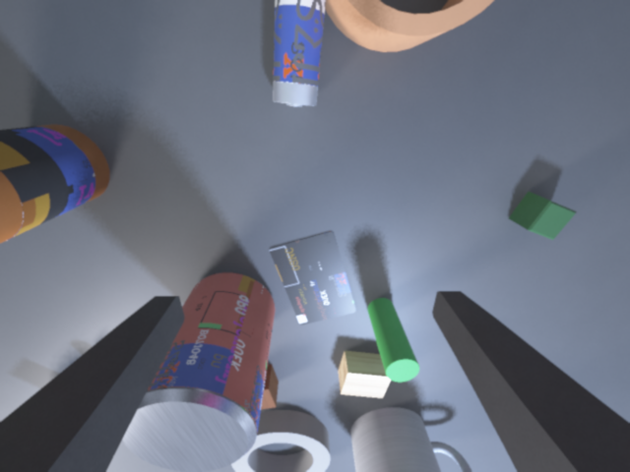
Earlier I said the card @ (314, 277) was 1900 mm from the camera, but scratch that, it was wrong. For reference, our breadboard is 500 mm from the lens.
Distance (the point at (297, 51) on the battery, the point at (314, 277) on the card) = 161 mm
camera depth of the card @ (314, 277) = 237 mm
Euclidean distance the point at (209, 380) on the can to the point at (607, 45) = 301 mm
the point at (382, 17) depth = 120 mm
